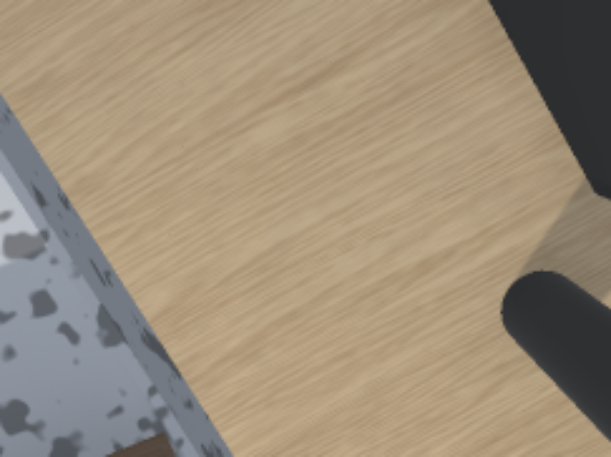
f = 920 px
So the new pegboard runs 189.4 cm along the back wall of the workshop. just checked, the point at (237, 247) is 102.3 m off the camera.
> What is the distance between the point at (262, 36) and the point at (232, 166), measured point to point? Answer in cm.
approx 14.4 cm
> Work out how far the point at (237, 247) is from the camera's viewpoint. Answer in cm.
Roughly 102.3 cm. The 102.3 m figure must have the wrong number or unit.
